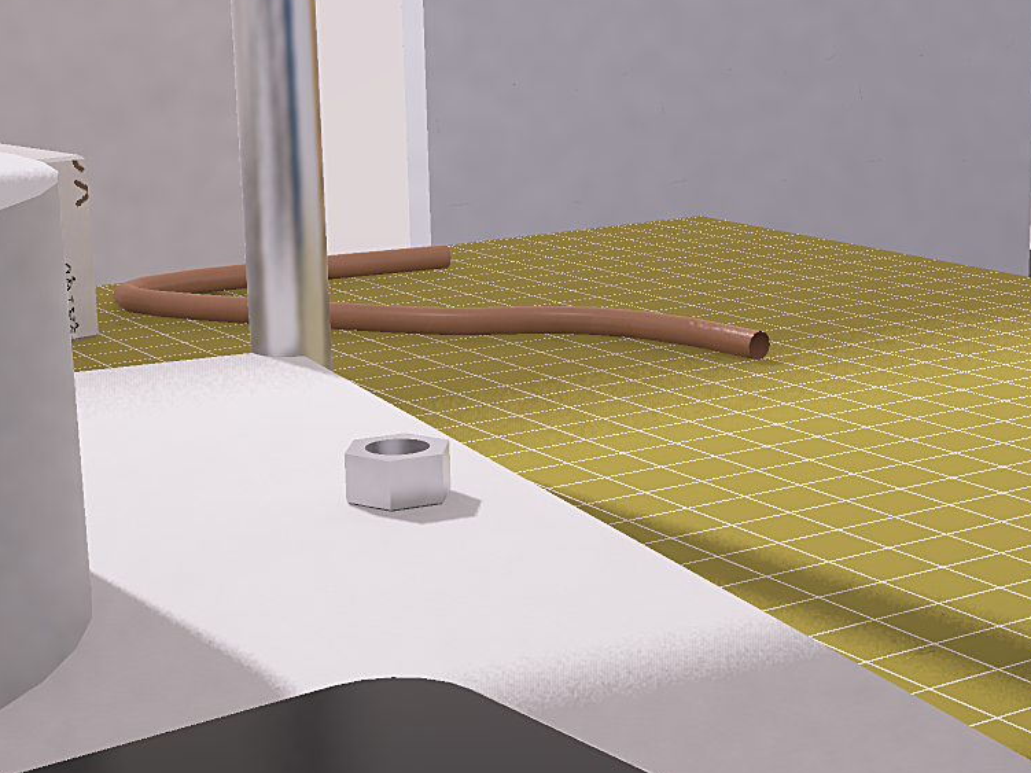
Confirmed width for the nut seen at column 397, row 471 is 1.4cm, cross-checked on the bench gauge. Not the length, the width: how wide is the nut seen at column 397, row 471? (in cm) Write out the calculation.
Real size ≈ 1.4 cm, as given
No estimate is needed, so the answer is 1.4 cm.
